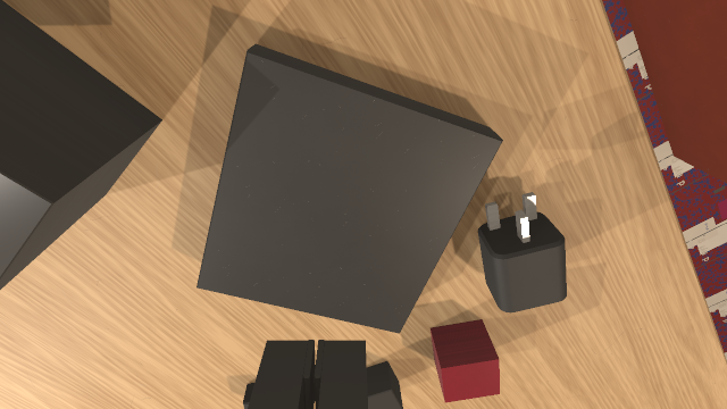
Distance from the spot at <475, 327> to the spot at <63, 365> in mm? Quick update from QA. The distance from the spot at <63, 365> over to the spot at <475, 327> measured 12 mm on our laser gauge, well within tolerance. Roughly 297 mm. The 12 mm figure must have the wrong number or unit.
